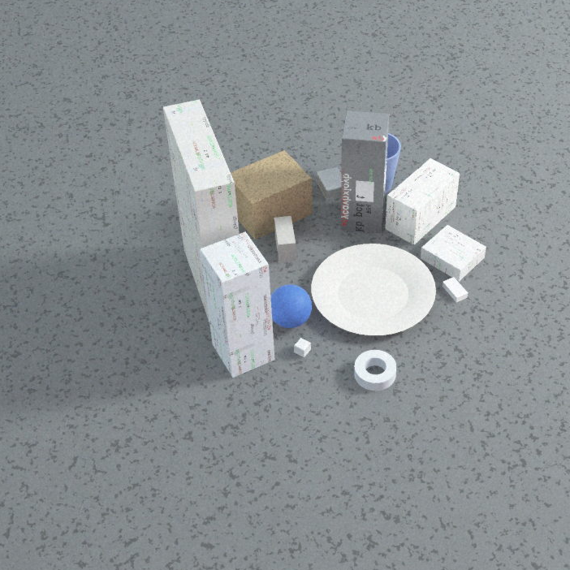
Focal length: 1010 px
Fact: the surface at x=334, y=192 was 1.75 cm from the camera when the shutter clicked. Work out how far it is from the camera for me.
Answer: That 1.75 cm doesn't fit this picture. I'd estimate 1.75 m.
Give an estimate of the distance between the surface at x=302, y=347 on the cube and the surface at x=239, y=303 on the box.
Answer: Looks like 0.16 m.
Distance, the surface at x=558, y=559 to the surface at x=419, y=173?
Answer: Estimated: 0.68 m.
